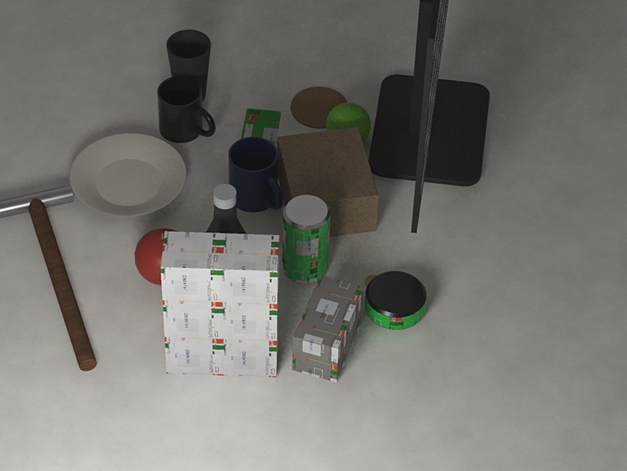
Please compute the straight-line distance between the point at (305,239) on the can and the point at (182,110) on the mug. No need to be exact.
about 0.3 m
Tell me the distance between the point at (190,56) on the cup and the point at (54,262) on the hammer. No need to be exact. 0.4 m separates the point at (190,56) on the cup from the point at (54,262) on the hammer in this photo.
0.4 m
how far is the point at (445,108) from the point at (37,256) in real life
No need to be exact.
about 0.6 m
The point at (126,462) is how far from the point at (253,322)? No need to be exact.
about 0.2 m
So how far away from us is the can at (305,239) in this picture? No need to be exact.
about 2.5 m
